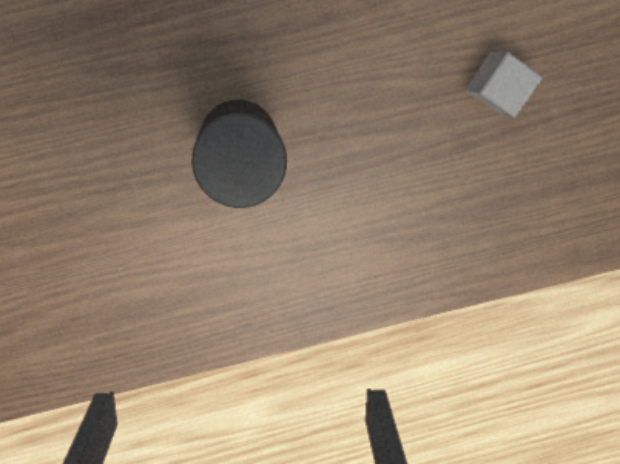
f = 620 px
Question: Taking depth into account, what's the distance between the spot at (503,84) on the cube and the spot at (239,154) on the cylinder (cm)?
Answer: 13.5 centimeters.

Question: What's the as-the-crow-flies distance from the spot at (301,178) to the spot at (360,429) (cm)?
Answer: 16.2 centimeters.

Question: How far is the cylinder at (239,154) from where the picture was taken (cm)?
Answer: 25.3 centimeters.

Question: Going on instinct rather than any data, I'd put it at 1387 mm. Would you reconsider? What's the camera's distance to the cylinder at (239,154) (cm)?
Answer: 25.3 centimeters.

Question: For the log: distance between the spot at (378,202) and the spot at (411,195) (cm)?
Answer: 1.8 centimeters.

